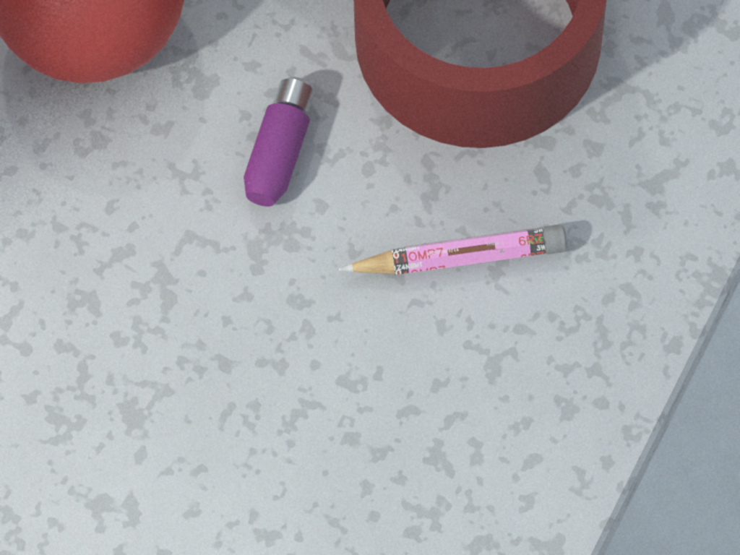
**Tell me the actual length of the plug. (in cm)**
5.2 centimeters

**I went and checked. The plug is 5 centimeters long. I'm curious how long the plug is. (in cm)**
5 centimeters

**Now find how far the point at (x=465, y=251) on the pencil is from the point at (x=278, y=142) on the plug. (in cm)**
7.9 centimeters

